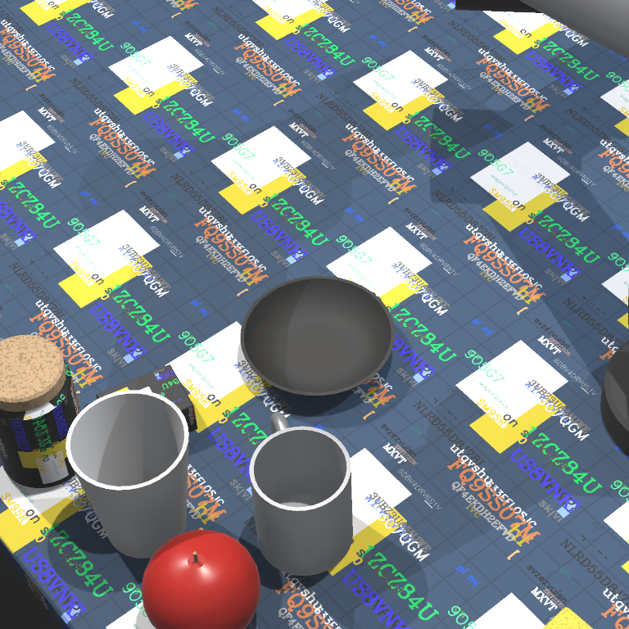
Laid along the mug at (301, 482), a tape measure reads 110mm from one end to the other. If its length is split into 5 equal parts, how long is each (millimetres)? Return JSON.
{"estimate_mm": 22}
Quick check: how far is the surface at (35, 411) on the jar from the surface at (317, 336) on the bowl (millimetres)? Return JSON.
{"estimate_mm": 258}
